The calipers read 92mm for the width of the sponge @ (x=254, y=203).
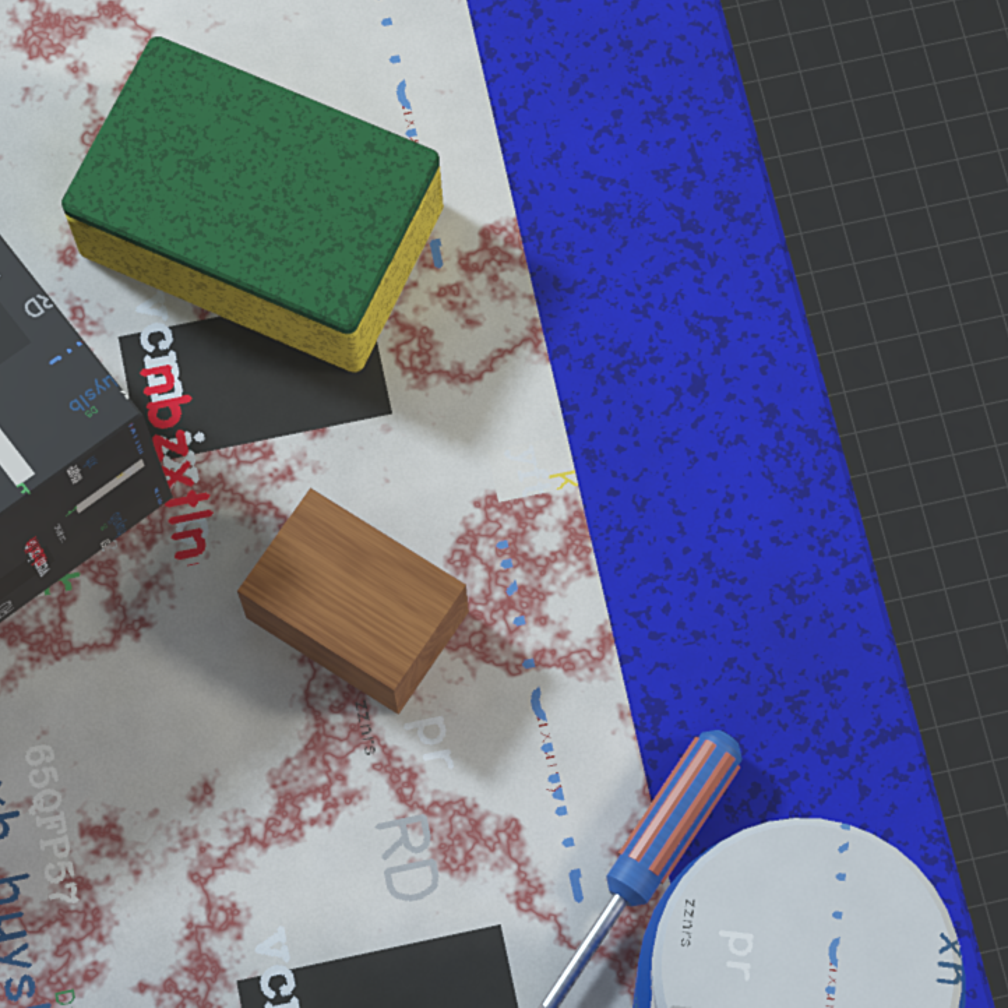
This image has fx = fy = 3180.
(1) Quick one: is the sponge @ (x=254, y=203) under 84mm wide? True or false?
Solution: False.
